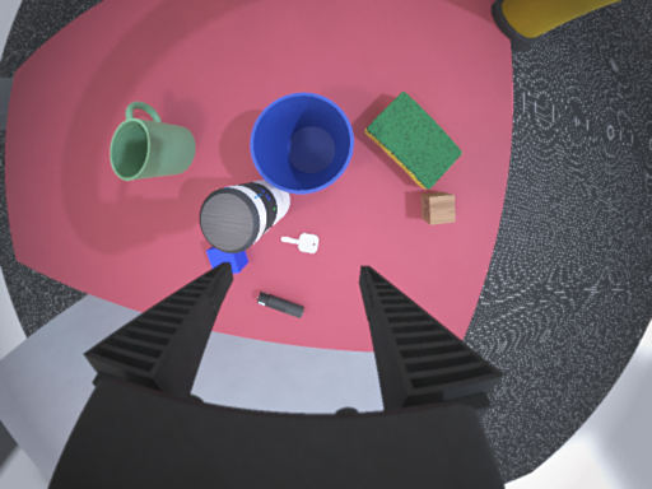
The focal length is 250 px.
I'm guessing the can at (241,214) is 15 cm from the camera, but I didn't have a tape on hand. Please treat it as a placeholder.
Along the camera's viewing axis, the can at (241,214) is 18 cm out.
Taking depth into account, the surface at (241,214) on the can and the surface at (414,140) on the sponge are 20 cm apart.
